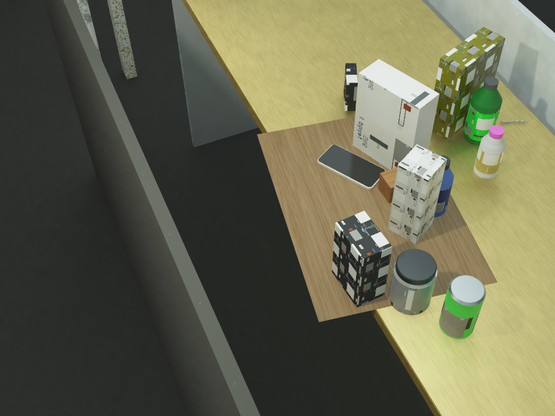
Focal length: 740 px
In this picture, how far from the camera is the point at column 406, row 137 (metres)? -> 1.56 m
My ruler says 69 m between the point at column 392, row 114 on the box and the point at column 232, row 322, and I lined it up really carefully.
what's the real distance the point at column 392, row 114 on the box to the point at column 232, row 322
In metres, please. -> About 0.93 m, going by the photo. Is 69 m a typo?
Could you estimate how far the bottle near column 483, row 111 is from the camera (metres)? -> 1.64 m
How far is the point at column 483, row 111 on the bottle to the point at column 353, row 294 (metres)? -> 0.53 m
